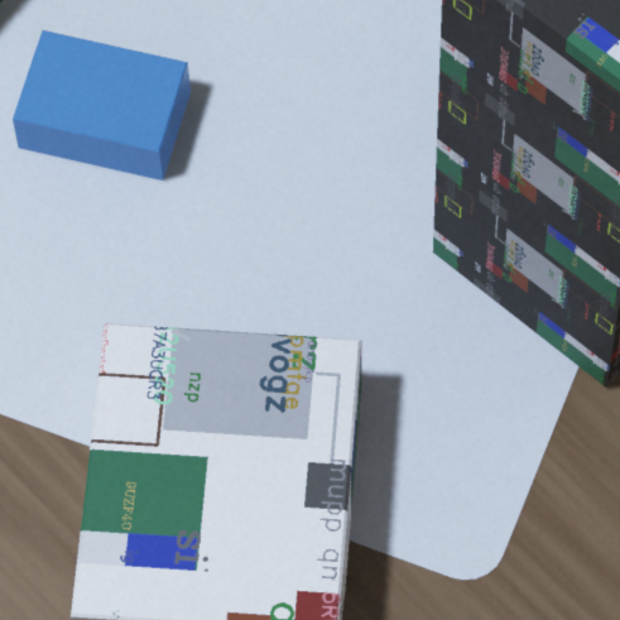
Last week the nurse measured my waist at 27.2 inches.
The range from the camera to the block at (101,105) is 39.1 inches.
